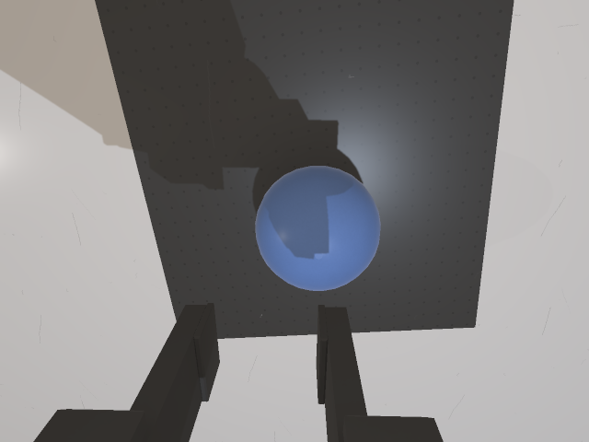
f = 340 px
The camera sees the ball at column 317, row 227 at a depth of 5.9 inches.
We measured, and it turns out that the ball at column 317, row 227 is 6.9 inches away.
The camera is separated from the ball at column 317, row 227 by 6.9 inches.
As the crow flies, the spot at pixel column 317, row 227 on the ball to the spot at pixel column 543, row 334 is 9.4 inches.
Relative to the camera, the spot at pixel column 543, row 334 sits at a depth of 11.1 inches.
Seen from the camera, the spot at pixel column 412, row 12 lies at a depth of 8 inches.
